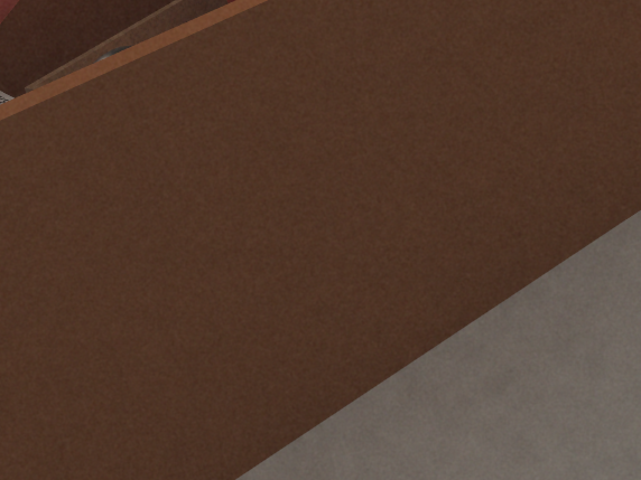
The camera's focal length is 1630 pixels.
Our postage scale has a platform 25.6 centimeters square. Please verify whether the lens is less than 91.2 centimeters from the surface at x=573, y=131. yes
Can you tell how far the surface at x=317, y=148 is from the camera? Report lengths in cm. about 53.8 centimeters
